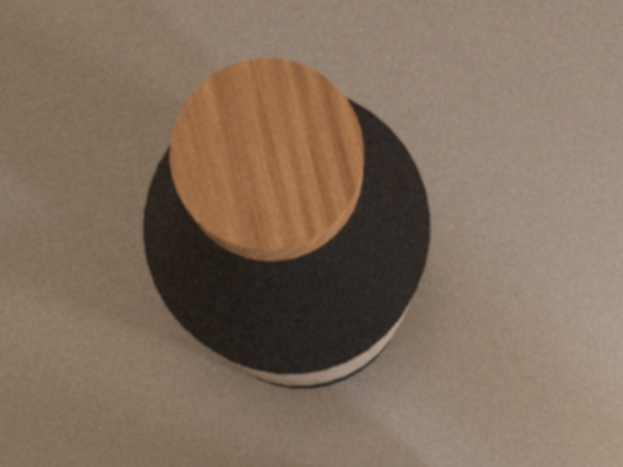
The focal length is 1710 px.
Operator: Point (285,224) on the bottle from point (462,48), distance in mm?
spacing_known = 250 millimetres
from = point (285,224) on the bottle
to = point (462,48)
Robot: 250 mm
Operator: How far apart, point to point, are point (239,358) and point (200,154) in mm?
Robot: 95 mm
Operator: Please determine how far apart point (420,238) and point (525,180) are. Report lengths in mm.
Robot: 154 mm
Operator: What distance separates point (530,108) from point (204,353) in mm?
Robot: 119 mm
